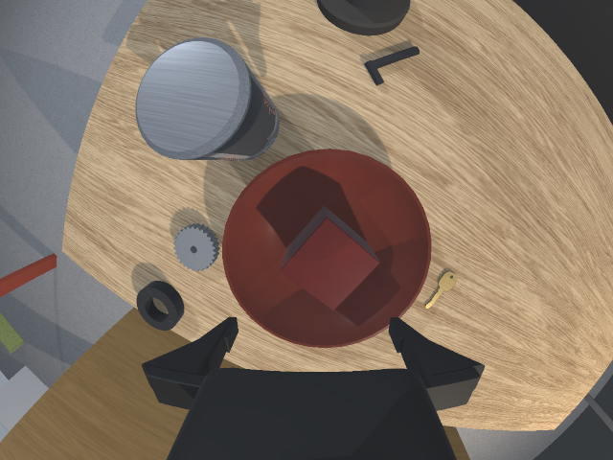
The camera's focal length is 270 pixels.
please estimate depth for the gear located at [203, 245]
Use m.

0.241 m

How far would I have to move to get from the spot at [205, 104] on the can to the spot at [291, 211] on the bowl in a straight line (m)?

0.141 m

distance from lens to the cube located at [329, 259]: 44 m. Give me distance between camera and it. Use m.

About 0.194 m, going by the photo. Is 44 m a typo?

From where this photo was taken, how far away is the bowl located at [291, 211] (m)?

0.241 m

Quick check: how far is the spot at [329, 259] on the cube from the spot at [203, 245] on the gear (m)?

0.124 m

